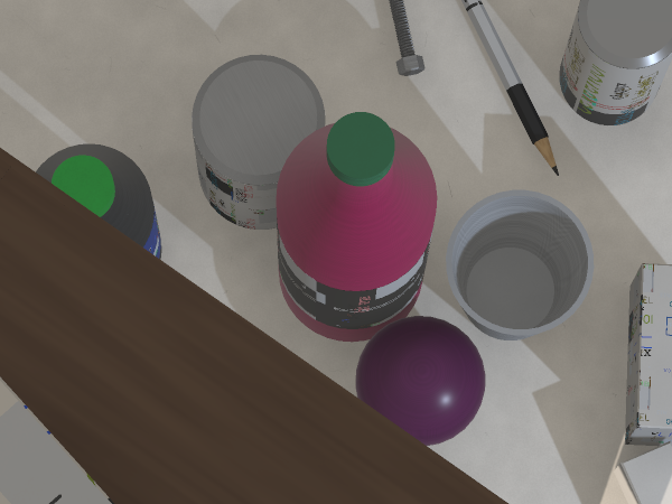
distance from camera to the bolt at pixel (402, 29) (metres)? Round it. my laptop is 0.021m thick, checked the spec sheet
1.8m
